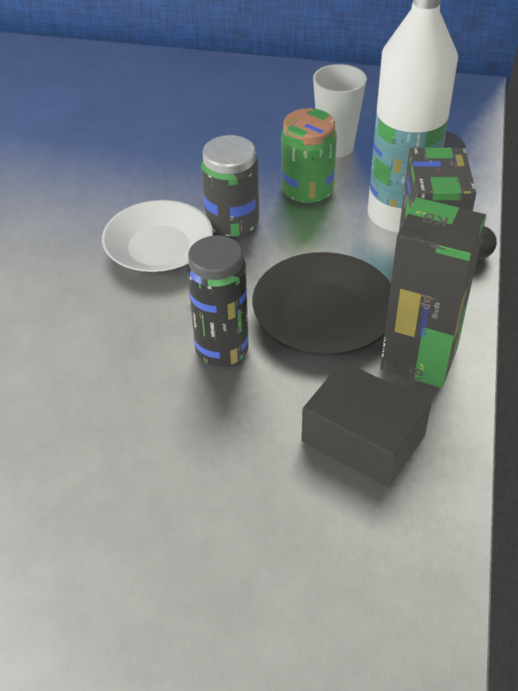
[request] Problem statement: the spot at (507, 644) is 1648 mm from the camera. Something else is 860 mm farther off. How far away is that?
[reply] 2508 mm
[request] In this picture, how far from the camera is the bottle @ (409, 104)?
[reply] approx. 1117 mm
